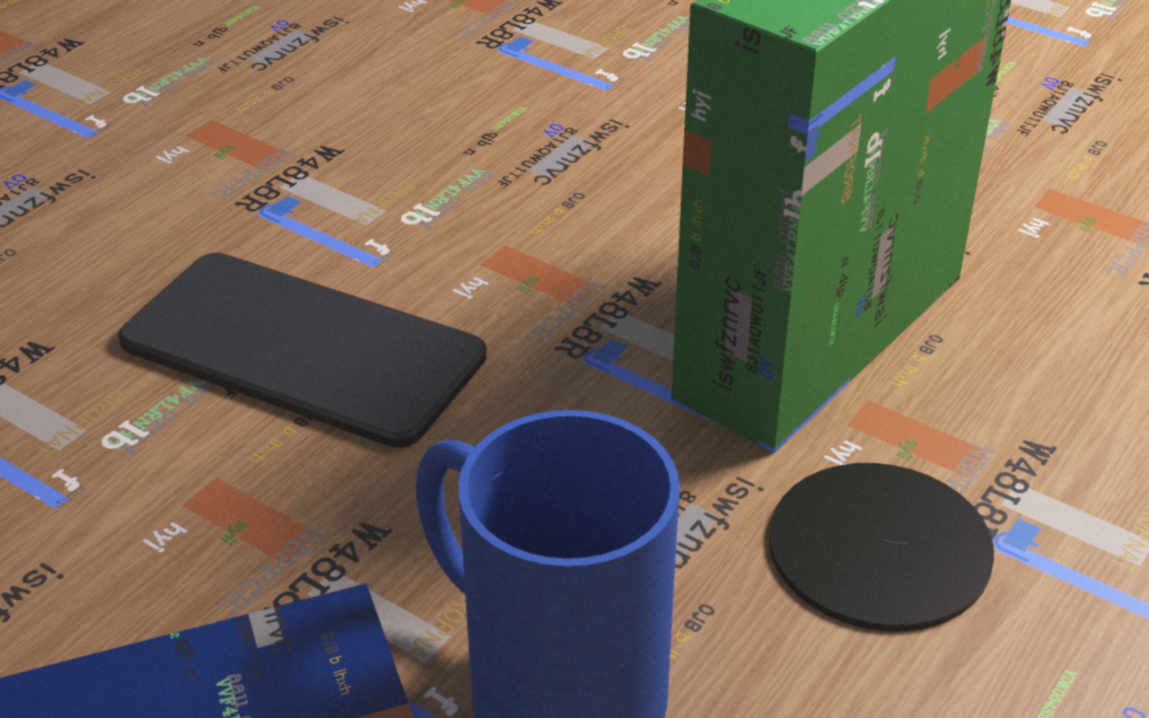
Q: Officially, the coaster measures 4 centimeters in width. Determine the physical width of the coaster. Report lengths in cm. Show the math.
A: Real size = 4.0 cm (from the question)
No estimate is needed, so the answer is 4.0 cm.
